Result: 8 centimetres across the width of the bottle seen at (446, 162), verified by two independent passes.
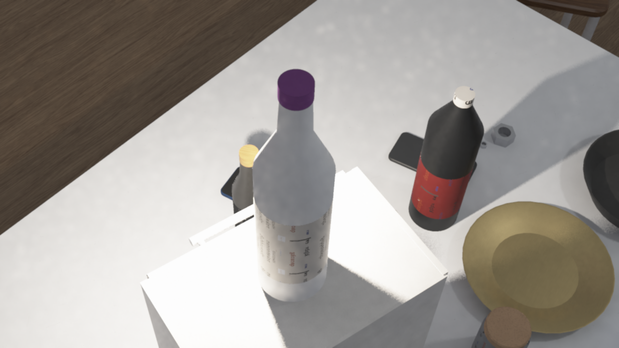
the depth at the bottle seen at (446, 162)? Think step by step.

True size: about 8.0 cm (as stated)
Opposite edges: (421, 150), (473, 166)
Apparent size = sqrt((473 - 421)^2 + (166 - 150)^2) = 54 px
Focal length: about 810 px
Depth = focal length * true size / apparent size = 810 * 8.0 / 54 = 120.0 cm
